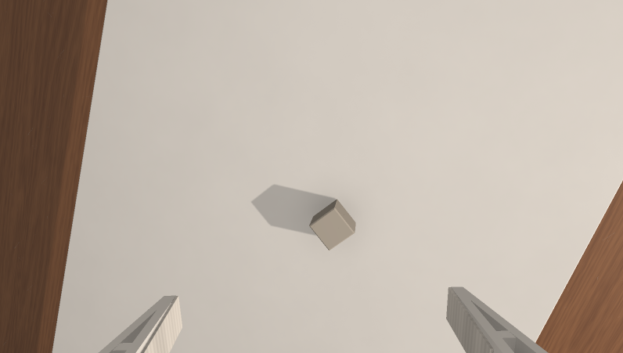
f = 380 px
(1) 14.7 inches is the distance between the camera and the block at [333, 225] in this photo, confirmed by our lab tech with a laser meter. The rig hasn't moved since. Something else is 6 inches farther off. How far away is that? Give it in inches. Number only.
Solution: 20.7
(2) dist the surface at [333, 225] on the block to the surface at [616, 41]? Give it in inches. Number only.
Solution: 12
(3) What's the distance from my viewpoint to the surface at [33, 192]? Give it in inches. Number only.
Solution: 46.1
